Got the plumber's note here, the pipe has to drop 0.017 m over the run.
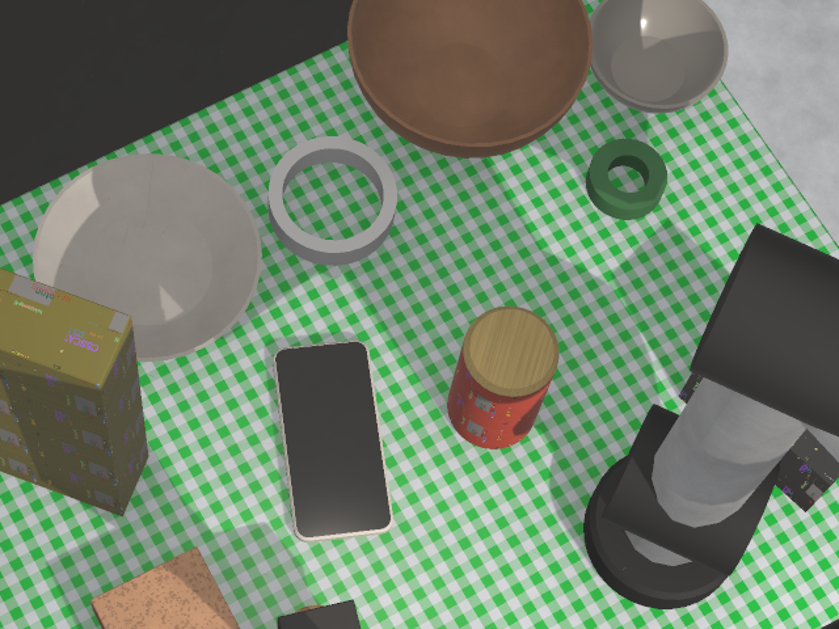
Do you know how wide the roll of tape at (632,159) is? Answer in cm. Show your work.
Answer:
Depth ≈ 157.5 cm
Edge pixels: (591, 161), (661, 196)
Span in pixels = √((661 - 591)² + (196 - 161)²) = 78 px
Focal length ≈ 2070 px
Real span = depth · span in pixels / focal length = 157.5 · 78 / 2070 = 5.9 cm
